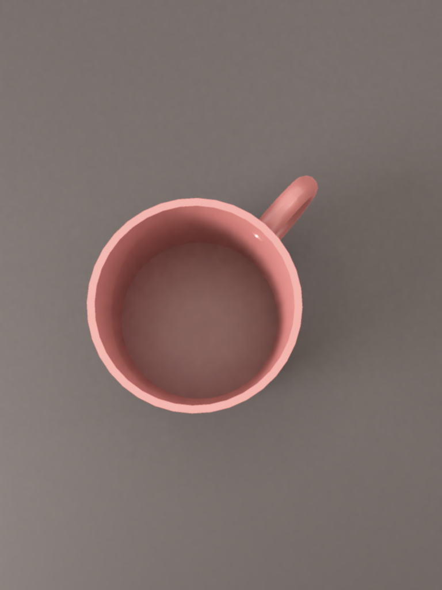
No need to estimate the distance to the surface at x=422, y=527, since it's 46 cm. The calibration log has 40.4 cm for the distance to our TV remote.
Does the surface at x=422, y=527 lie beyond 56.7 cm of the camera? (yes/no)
No.

